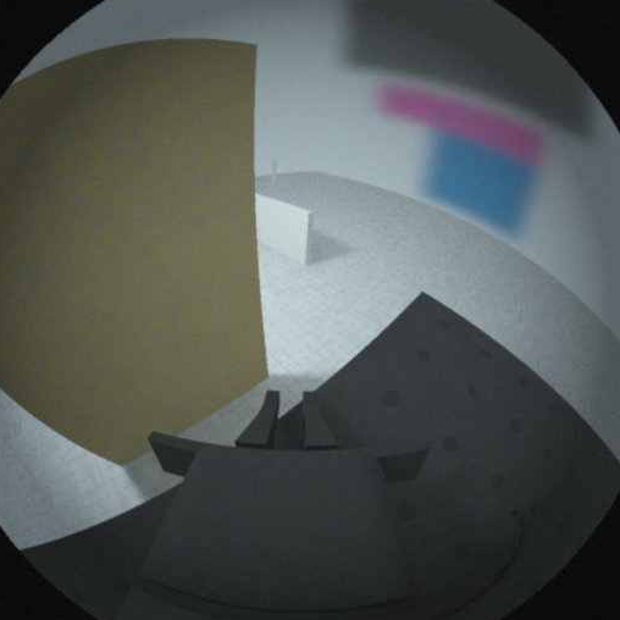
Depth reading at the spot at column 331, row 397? About 0.14 m from the camera.
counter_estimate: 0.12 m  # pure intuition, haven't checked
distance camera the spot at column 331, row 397 It's 0.14 m away.
